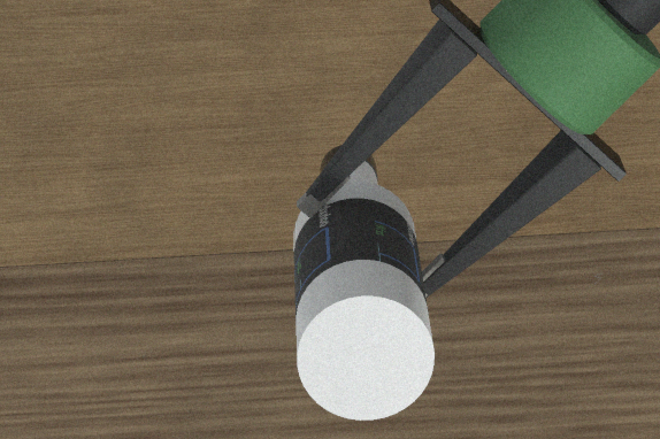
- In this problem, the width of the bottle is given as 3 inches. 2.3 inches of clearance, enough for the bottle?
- No
